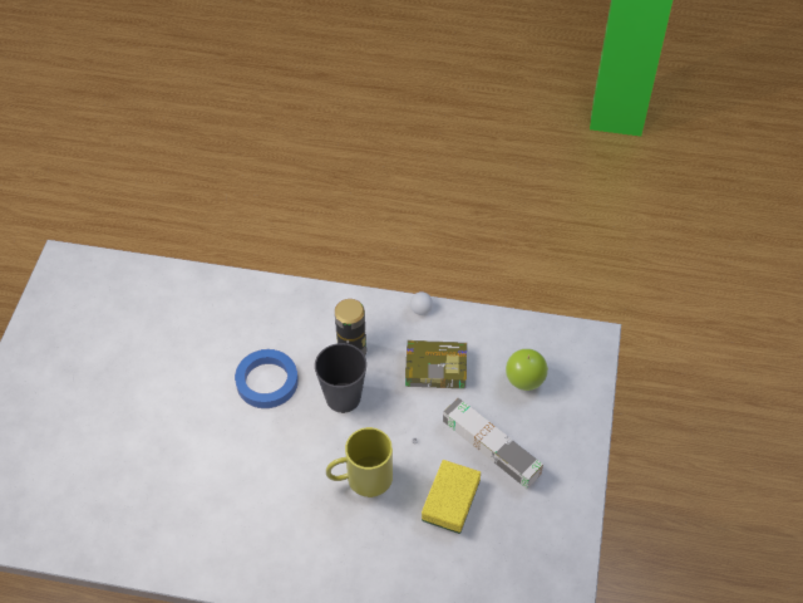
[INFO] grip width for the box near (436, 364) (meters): 0.11
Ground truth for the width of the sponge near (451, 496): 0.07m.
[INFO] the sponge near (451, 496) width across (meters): 0.07
